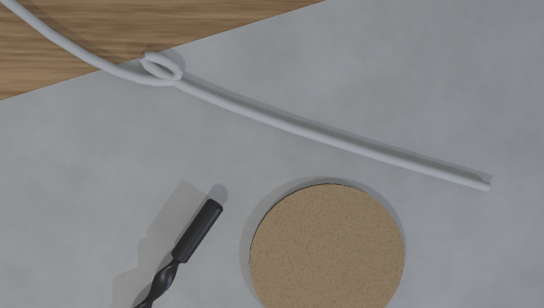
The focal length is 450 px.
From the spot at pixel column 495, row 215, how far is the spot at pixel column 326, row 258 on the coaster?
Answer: That's roughly 0.116 metres.
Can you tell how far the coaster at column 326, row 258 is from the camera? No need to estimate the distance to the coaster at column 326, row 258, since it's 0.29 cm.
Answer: About 0.294 metres, going by the photo. Is 0.29 cm a typo?
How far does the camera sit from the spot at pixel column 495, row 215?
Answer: Close to 0.307 metres.
